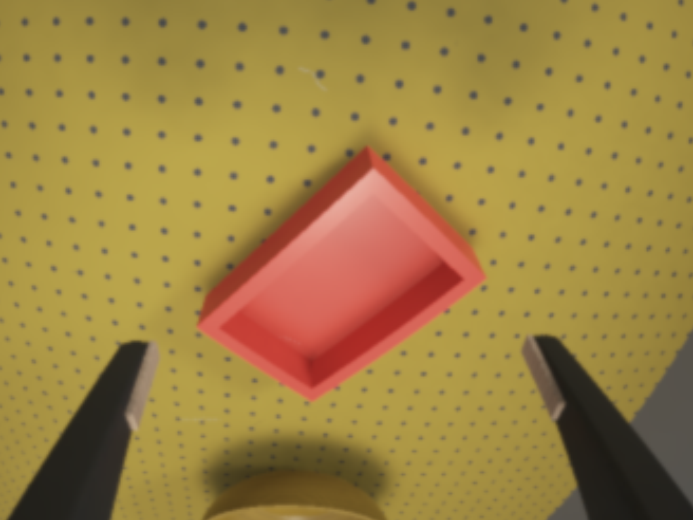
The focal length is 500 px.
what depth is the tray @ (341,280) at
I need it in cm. 20.1 centimetres.
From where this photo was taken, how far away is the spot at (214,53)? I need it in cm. 15 centimetres.
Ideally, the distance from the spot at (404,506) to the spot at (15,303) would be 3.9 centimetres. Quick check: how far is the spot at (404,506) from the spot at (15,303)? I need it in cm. 27.7 centimetres.
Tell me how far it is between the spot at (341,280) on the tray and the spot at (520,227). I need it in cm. 7.7 centimetres.
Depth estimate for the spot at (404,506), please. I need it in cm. 32 centimetres.
